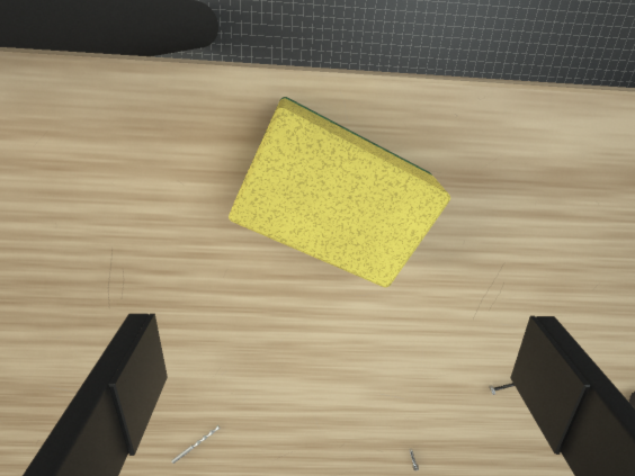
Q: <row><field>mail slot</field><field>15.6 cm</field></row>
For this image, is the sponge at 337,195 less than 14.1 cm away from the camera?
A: No
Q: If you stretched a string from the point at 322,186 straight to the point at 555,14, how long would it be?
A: The distance is about 97.9 cm.
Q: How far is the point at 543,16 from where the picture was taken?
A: The depth is 88.9 cm.
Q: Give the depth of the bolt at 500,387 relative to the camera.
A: Estimated at 31.6 cm.
